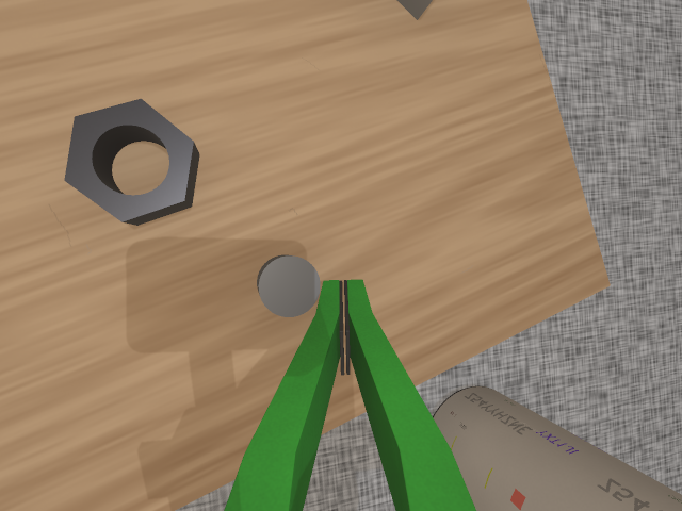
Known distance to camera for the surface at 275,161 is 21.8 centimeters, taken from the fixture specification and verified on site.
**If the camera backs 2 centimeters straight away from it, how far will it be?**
It works out to 23.8 centimeters.

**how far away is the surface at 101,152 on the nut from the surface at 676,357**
It comes to 42.7 centimeters.

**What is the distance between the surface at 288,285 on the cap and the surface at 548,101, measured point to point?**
It comes to 22.7 centimeters.

